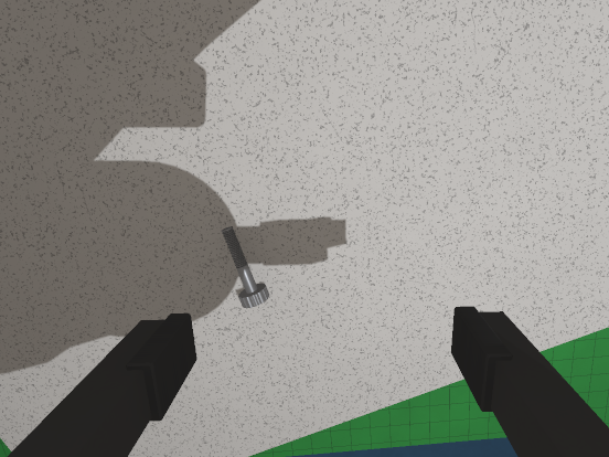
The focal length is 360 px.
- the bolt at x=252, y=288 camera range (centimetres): 24.2
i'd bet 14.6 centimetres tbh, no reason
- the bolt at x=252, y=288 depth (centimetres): 24.2
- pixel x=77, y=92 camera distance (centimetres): 22.8
